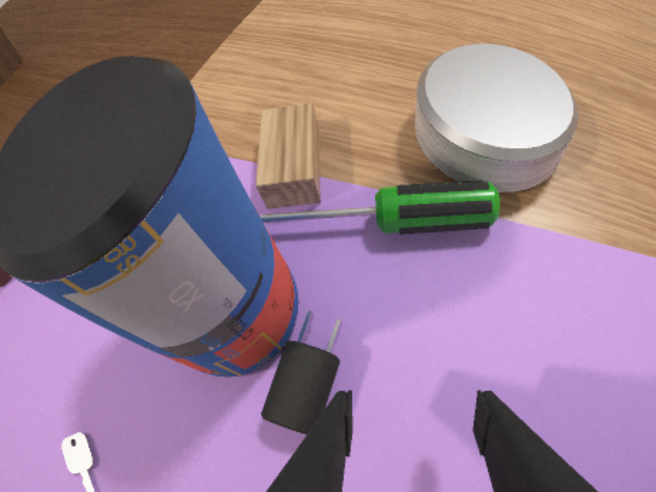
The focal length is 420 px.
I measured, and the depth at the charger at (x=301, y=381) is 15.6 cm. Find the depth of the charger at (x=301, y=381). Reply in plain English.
The camera sees the charger at (x=301, y=381) at a depth of 15.6 cm.
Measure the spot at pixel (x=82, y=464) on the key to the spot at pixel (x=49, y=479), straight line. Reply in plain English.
Measured in 3D, the distance from the spot at pixel (x=82, y=464) on the key to the spot at pixel (x=49, y=479) is 3.1 cm.
